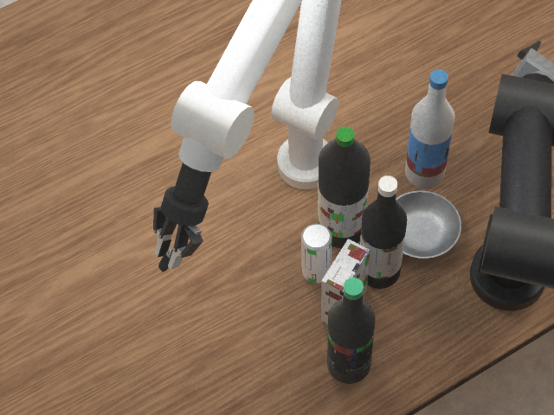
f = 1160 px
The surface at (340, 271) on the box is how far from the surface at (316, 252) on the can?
About 0.08 m.

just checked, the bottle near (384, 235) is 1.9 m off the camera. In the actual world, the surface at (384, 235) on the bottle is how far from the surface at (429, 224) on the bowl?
About 0.24 m.

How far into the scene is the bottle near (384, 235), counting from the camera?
1.9 m.

